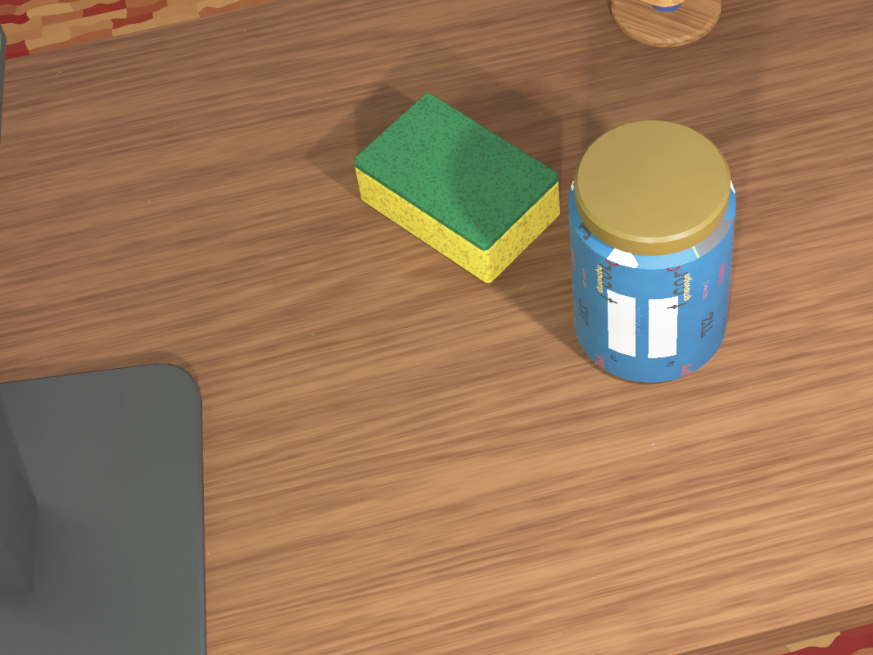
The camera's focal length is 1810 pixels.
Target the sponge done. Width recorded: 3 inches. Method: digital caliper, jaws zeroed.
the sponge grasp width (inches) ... 3
